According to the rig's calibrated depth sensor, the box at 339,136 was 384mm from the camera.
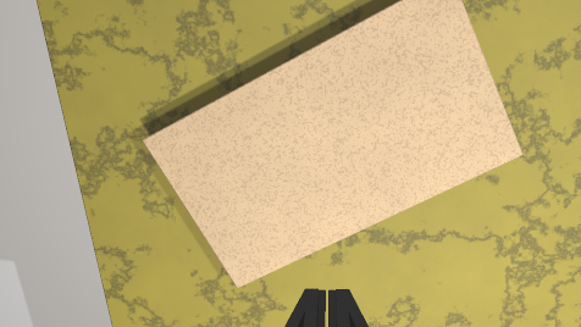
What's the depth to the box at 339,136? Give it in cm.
38.4
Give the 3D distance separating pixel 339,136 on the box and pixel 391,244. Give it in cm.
14.6
